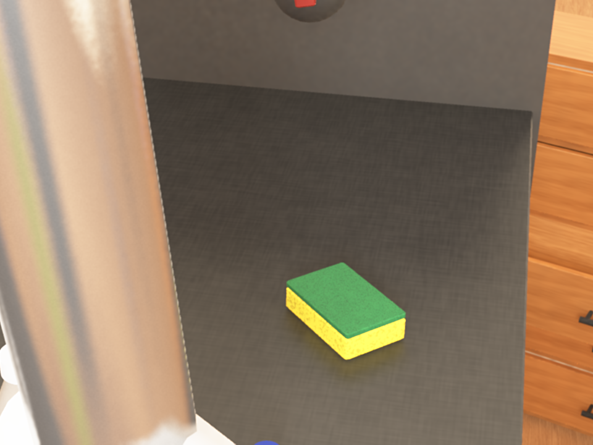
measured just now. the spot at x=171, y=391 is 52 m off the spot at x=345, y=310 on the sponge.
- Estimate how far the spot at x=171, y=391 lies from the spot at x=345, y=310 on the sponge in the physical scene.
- It looks closer to 51.7 centimetres, so I'd double-check that 52 m.
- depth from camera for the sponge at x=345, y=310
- roughly 103.9 centimetres
